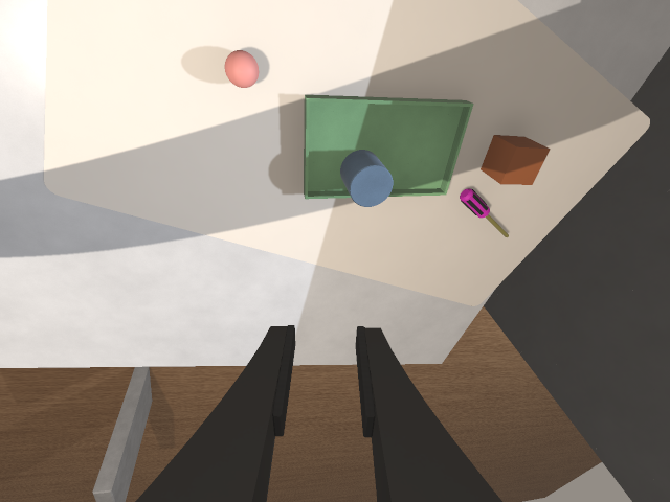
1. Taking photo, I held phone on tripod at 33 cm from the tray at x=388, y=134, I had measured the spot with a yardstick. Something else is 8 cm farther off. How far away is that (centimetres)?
41
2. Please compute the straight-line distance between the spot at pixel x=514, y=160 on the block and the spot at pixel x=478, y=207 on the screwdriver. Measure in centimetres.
7.2
